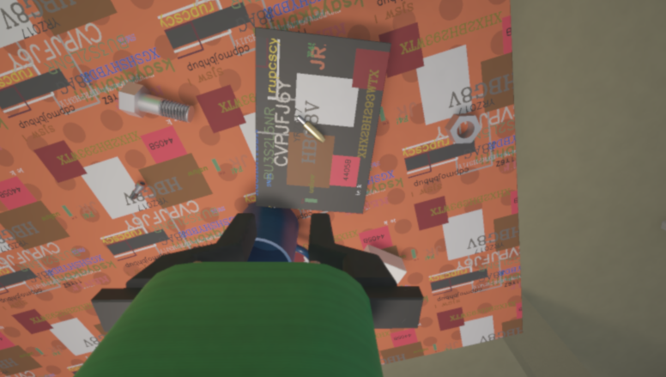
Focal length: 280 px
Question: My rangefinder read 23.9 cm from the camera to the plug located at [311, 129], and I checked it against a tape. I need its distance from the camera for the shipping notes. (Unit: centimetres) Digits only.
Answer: 23.9

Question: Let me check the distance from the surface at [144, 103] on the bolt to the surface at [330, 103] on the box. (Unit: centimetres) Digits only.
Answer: 15.6

